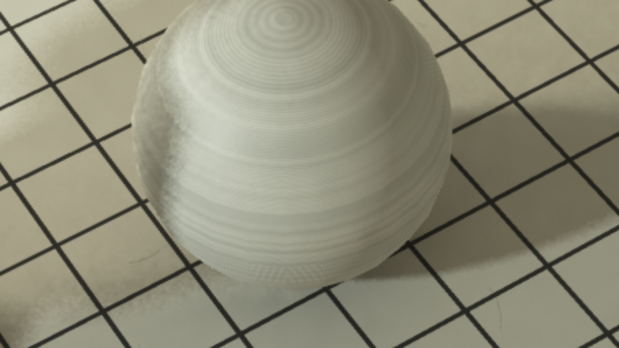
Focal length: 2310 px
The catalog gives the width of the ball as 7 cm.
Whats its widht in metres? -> 0.07 meters
